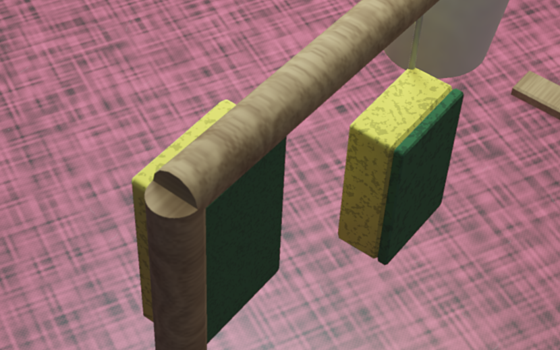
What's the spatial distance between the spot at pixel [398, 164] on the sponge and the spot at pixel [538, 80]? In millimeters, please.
531 mm
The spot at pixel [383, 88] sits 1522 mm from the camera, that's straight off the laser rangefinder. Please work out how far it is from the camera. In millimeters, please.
1522 mm
